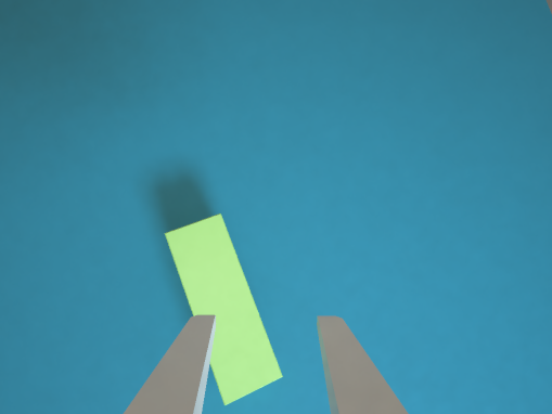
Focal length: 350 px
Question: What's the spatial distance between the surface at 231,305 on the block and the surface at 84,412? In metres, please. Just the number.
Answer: 0.113

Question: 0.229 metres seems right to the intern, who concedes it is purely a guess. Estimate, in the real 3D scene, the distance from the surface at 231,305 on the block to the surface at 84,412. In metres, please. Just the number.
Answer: 0.113

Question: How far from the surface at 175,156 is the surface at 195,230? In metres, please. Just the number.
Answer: 0.075

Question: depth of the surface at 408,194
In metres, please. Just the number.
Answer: 0.285

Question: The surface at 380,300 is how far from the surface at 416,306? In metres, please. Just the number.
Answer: 0.03

